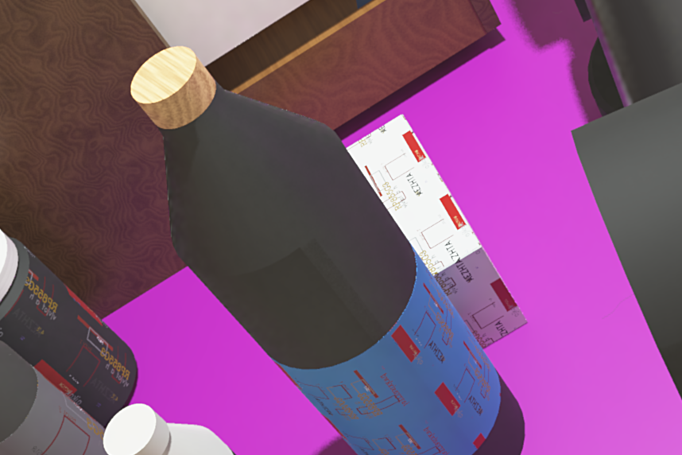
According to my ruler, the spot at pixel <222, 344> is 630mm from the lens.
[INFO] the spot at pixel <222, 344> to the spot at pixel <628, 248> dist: 368mm
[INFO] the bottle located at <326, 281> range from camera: 408mm
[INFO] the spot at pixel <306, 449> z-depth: 569mm
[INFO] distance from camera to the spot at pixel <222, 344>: 630mm
